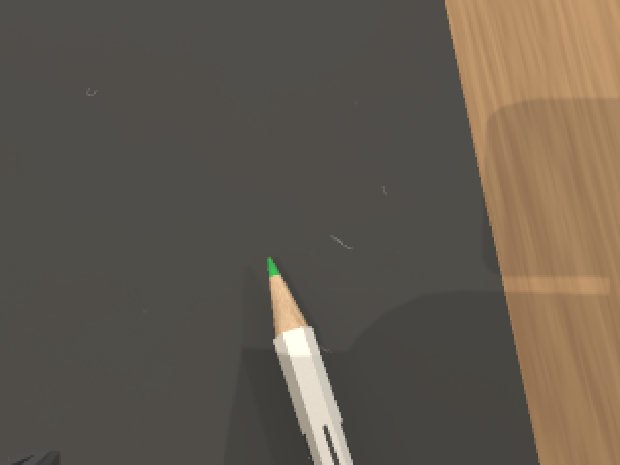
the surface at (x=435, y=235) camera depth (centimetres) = 25.4
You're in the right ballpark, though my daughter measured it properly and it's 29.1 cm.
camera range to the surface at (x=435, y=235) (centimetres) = 29.1
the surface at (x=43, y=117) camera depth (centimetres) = 30.4
